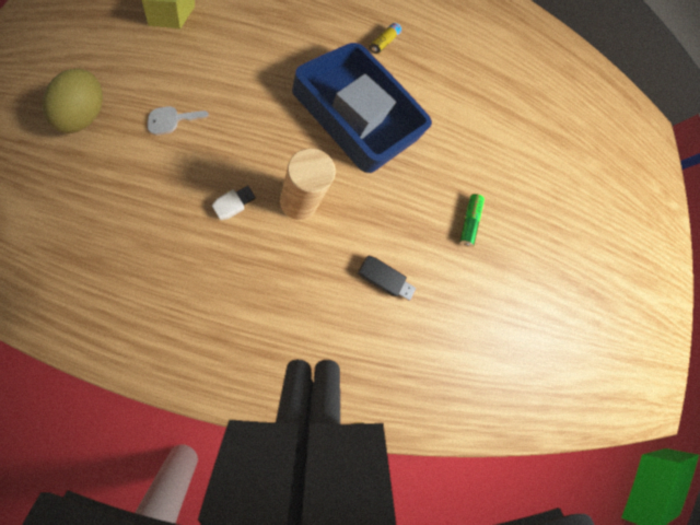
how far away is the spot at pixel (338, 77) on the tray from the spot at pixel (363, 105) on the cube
6.8 centimetres
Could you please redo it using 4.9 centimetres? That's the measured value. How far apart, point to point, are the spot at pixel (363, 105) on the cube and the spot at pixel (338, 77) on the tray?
4.9 centimetres
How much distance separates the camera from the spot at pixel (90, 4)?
17.6 centimetres
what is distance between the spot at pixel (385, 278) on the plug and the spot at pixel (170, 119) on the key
16.3 centimetres
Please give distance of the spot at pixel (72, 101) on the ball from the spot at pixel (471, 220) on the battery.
25.6 centimetres
